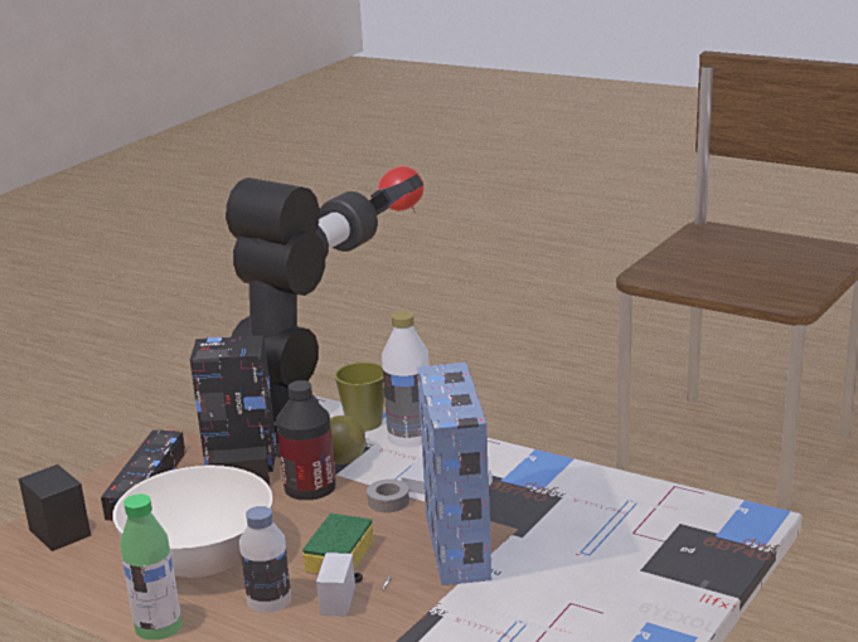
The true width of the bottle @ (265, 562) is 0.05 metres.
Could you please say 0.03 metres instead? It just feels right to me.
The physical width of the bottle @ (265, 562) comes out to 0.05 metres.
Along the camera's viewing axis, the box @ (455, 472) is 1.6 metres out.
